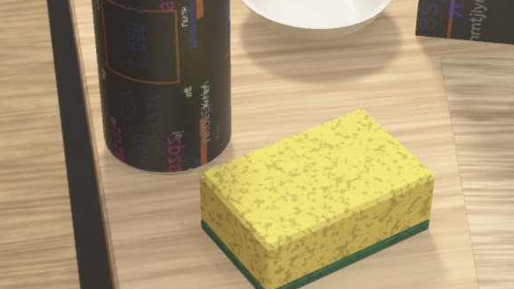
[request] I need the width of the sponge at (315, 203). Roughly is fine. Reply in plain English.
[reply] 7 centimetres or so.
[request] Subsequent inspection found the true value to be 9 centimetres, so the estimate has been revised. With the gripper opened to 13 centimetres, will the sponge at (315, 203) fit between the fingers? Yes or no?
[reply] Yes.
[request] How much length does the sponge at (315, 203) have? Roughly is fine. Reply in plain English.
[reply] 13 centimetres.
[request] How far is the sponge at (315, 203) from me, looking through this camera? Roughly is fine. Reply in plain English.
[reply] The depth is 83 centimetres.
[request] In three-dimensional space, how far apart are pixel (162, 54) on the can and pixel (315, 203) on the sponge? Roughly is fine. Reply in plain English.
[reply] I get 13 centimetres.
